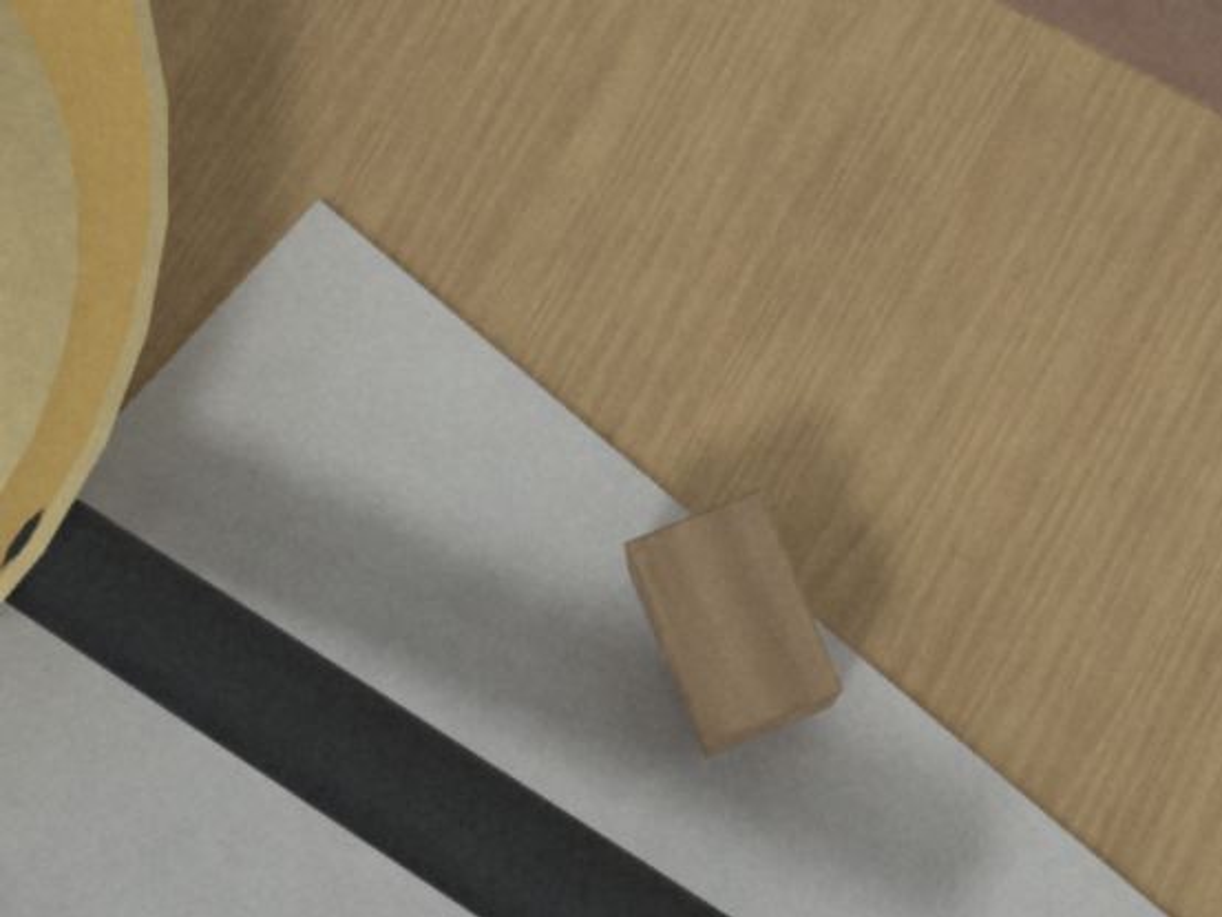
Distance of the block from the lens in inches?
Around 15 inches.
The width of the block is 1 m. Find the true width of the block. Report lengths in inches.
About 1 inch, going by the photo. Is 1 m a typo?
